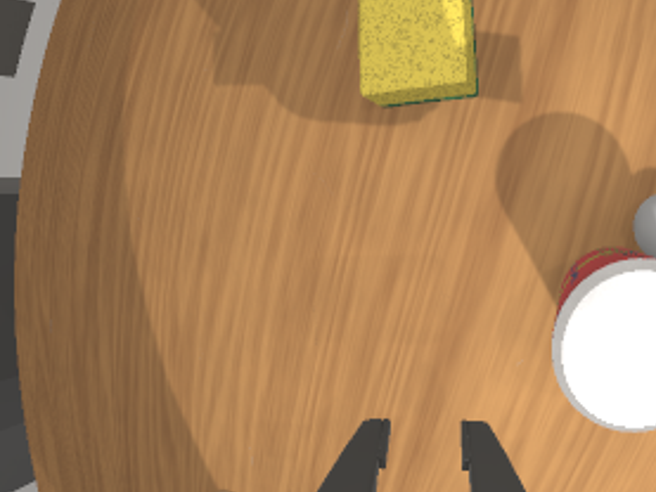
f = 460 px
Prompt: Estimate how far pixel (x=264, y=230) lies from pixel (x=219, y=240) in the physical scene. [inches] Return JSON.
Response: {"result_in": 1.9}

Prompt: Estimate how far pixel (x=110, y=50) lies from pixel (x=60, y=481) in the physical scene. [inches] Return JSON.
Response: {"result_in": 25.1}

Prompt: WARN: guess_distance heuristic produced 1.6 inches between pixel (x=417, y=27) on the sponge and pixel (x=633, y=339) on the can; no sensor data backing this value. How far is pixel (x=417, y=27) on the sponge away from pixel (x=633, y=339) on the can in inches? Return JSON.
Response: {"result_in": 8.3}

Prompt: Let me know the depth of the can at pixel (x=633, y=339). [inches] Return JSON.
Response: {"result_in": 5.1}

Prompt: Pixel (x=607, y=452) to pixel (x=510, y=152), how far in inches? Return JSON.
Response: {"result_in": 8.1}

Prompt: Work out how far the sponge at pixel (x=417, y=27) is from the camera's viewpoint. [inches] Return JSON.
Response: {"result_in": 10}

